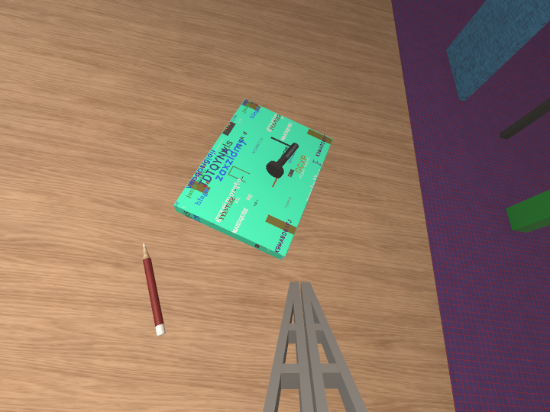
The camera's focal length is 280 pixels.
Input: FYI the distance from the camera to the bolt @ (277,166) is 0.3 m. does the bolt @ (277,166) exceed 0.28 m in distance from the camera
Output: Yep.
